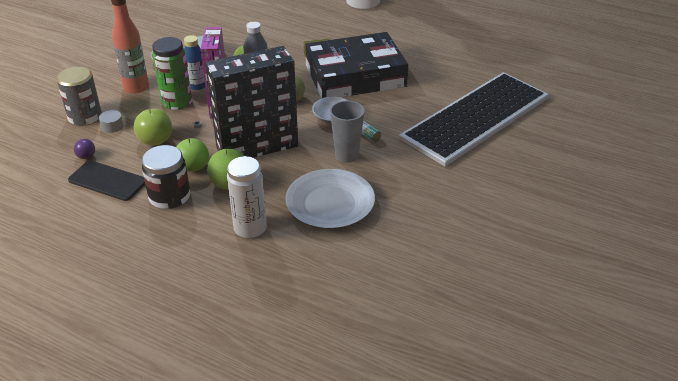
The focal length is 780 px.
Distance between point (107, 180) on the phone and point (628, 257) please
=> The straight-line distance between point (107, 180) on the phone and point (628, 257) is 3.3ft.
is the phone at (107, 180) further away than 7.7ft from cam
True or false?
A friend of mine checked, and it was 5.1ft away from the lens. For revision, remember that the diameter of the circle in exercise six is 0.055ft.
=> false
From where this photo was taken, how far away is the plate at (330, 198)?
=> Seen from the camera, the plate at (330, 198) lies at a depth of 5ft.
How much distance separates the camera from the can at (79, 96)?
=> Seen from the camera, the can at (79, 96) lies at a depth of 5.4ft.
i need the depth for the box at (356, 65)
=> The distance between the lens and the box at (356, 65) is 5.8ft.
